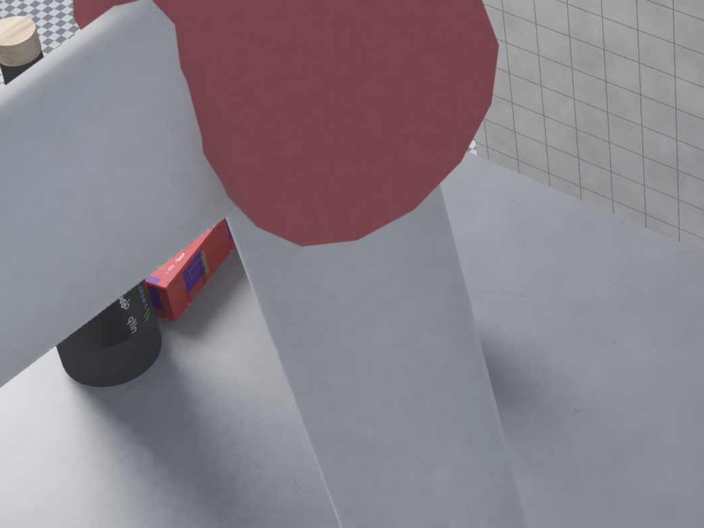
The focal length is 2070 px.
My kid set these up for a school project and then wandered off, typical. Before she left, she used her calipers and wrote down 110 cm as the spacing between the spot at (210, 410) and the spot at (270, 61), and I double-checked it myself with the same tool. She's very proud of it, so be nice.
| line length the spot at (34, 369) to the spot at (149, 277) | 13 cm |
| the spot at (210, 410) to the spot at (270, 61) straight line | 110 cm |
